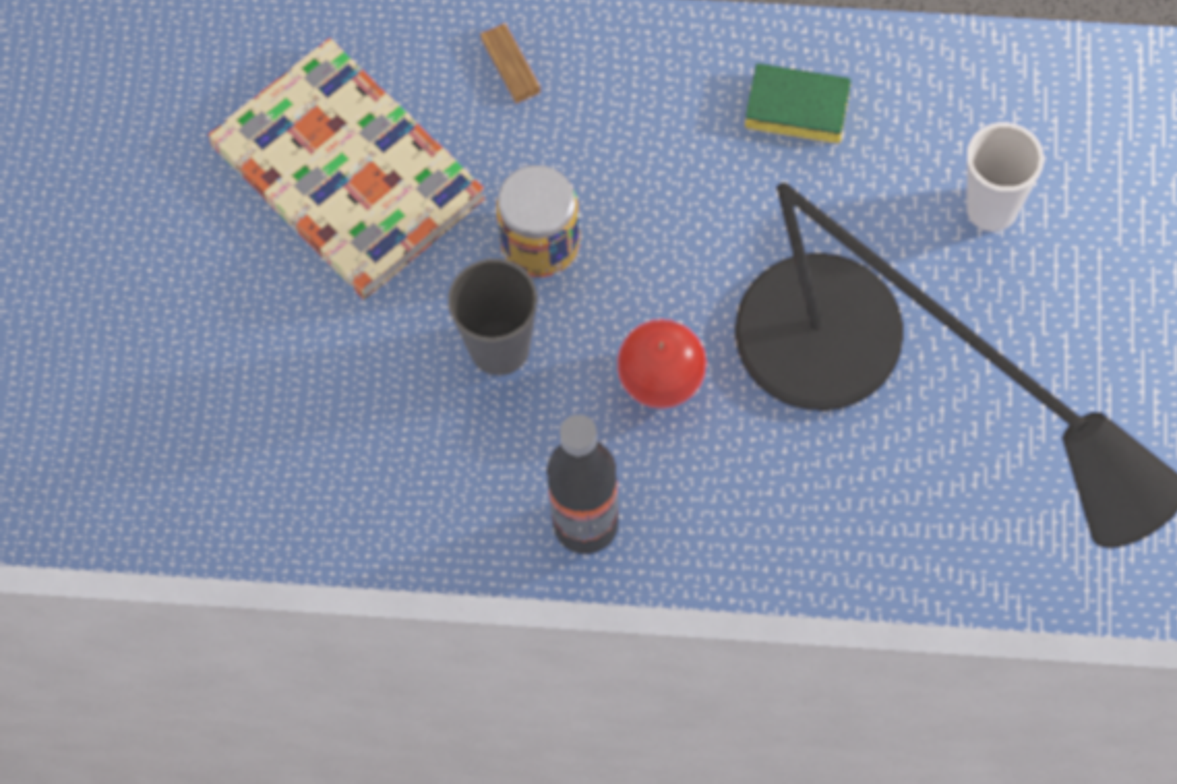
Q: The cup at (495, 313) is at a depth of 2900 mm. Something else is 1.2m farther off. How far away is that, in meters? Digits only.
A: 4.1
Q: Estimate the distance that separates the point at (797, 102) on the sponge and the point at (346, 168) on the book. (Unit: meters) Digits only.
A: 0.51
